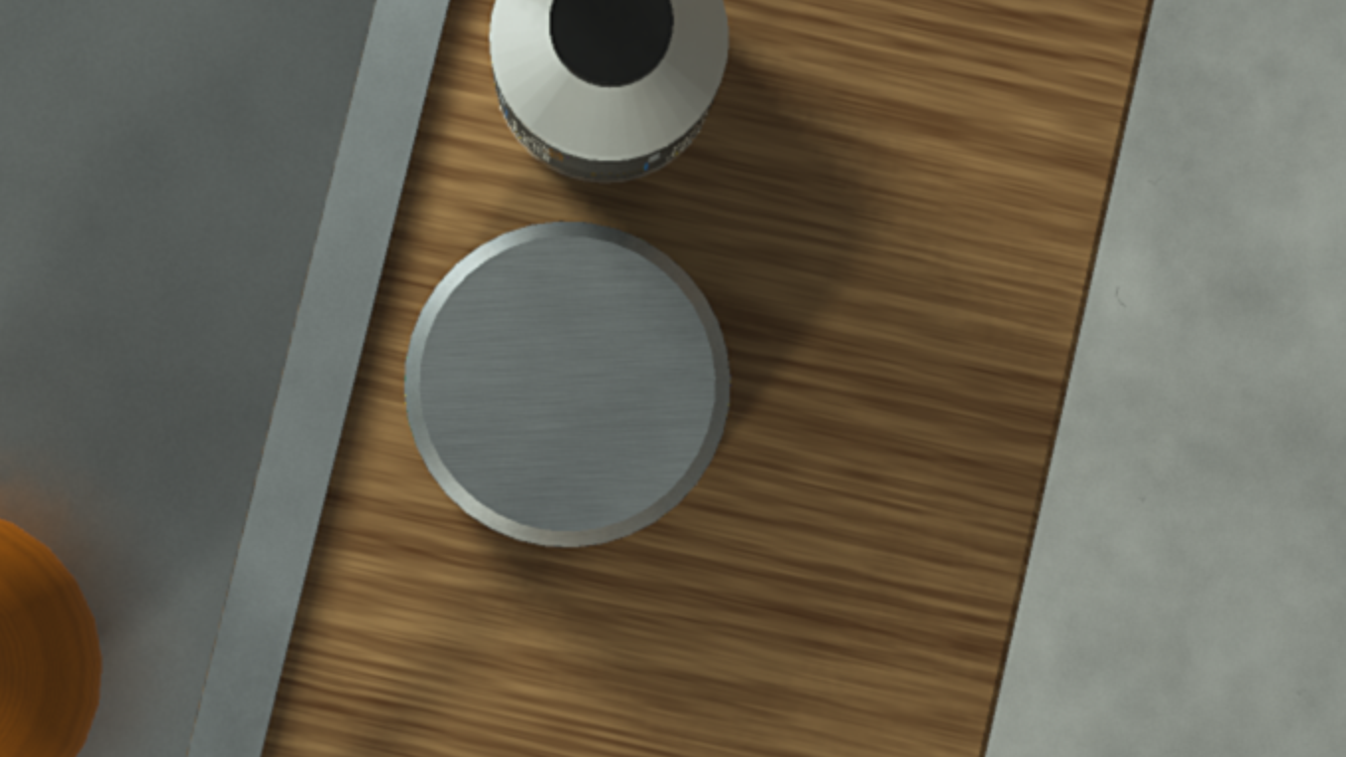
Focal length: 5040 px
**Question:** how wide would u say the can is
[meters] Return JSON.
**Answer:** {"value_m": 0.08}

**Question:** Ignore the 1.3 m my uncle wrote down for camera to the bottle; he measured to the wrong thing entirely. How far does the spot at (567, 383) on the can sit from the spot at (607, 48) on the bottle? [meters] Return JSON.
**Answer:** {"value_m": 0.13}

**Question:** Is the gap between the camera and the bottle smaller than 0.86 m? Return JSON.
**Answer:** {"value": false}

